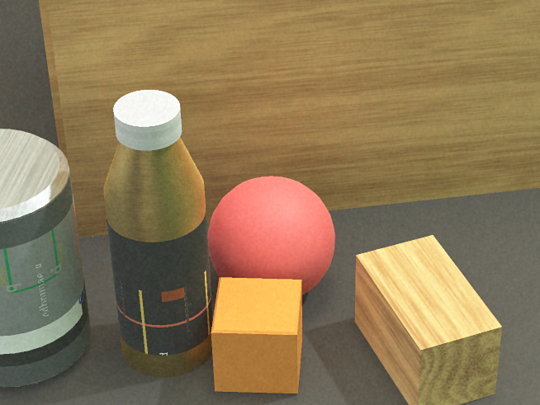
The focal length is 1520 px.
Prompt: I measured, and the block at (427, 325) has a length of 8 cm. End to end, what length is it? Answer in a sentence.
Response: No need to estimate: it's 8 cm.

